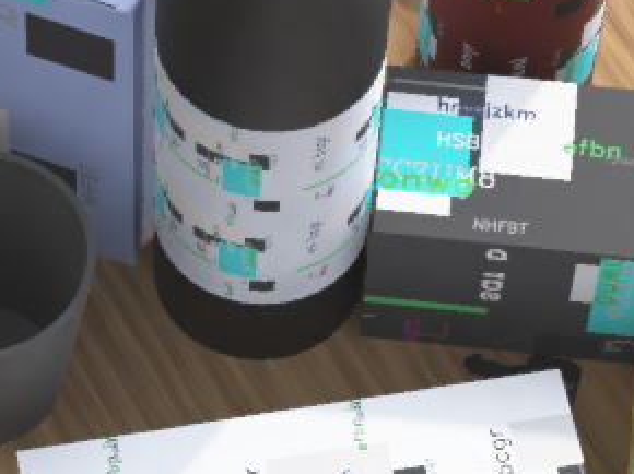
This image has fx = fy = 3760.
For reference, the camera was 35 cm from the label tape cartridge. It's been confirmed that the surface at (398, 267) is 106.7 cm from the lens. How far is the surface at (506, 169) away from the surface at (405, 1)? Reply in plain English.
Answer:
It comes to 11.7 cm.
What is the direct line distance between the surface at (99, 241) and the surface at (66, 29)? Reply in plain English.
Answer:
It comes to 10.6 cm.
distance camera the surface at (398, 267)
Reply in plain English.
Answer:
No need to estimate: it's 106.7 cm.
